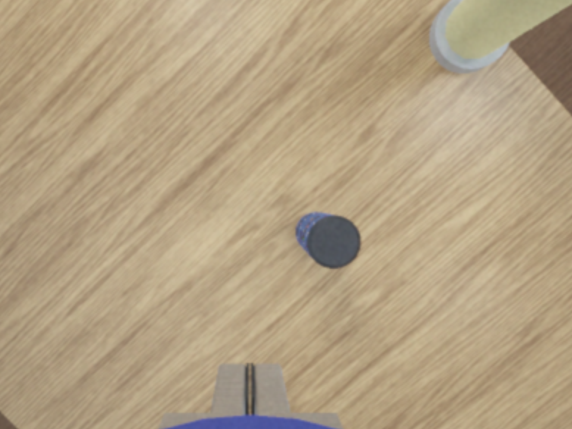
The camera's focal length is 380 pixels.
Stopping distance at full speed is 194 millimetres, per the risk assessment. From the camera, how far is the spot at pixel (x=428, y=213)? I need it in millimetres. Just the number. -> 522
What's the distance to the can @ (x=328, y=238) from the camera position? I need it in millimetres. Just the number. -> 378
